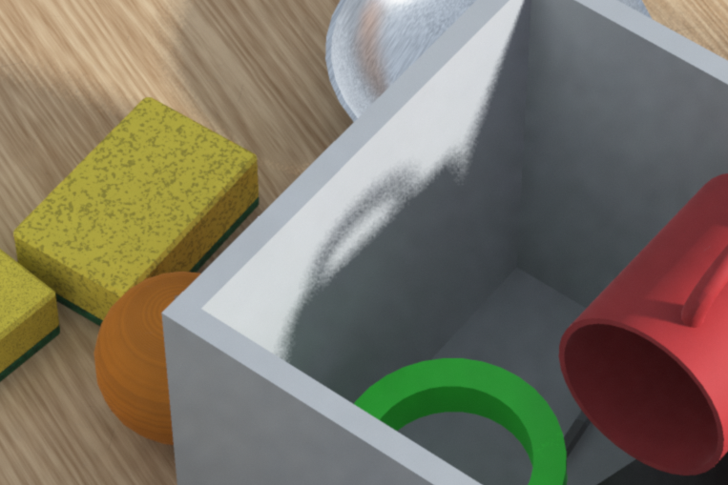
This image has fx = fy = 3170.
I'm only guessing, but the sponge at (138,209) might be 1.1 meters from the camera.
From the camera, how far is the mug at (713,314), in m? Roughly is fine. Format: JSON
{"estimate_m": 1.3}
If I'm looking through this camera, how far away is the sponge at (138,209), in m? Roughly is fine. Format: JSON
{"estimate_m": 1.6}
